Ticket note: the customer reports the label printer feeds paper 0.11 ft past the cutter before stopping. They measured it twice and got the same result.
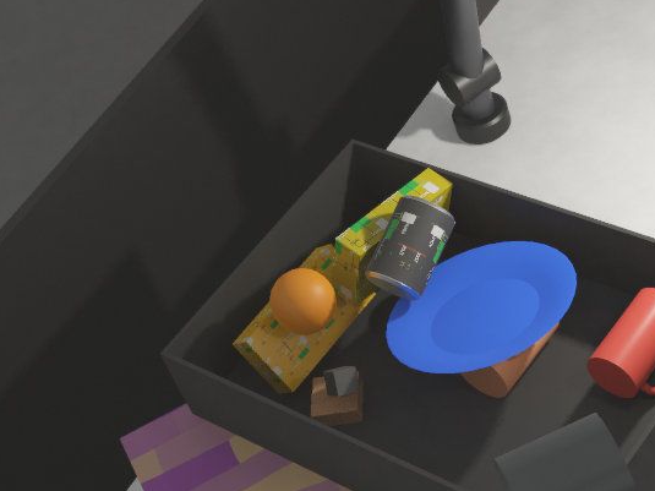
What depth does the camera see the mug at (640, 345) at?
Approx. 6.5 ft.
